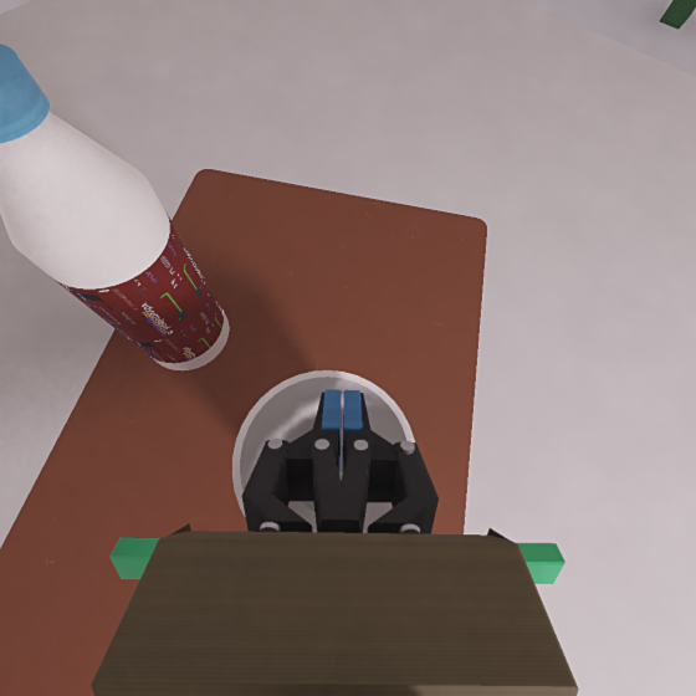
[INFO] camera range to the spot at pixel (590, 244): 321 mm
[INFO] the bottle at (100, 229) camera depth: 145 mm
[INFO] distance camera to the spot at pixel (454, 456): 246 mm
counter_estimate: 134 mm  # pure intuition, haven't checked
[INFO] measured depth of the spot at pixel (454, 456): 246 mm
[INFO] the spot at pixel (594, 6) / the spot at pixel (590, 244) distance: 2180 mm
